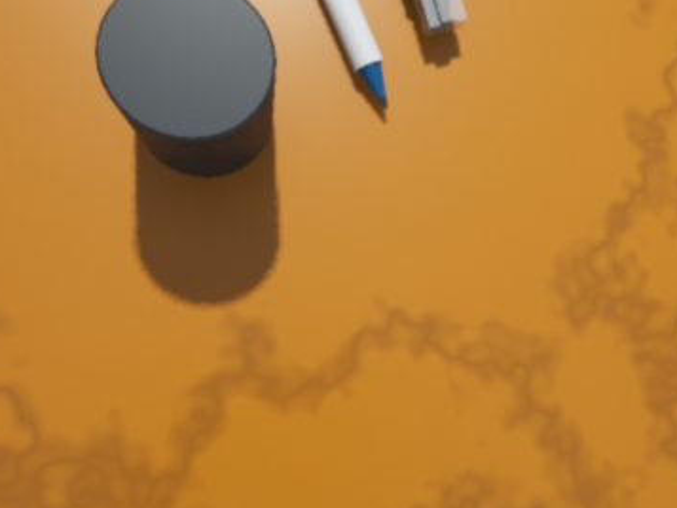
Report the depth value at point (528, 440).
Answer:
204 mm
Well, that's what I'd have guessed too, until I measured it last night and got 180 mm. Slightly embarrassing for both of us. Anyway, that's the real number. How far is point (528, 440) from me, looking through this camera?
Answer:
180 mm
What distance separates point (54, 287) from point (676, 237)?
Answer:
161 mm
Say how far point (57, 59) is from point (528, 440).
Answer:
148 mm
